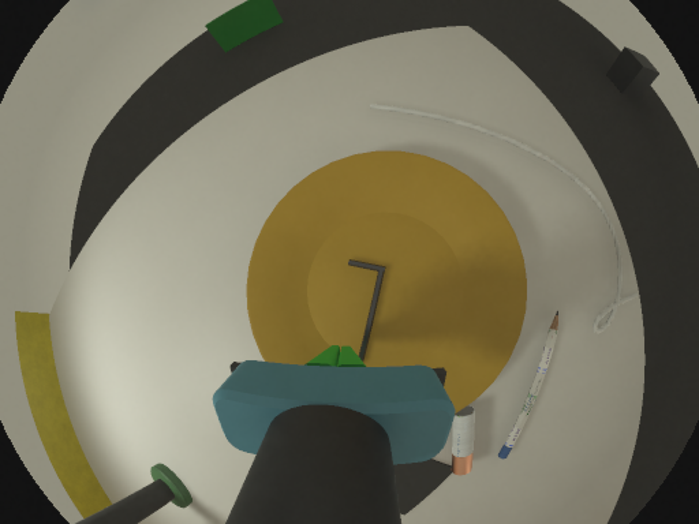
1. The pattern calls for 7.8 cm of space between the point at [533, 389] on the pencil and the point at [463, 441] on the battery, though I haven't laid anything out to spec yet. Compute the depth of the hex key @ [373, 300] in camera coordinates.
It's roughly 17.3 cm from the lens.
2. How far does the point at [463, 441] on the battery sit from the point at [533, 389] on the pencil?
Around 7.2 cm.
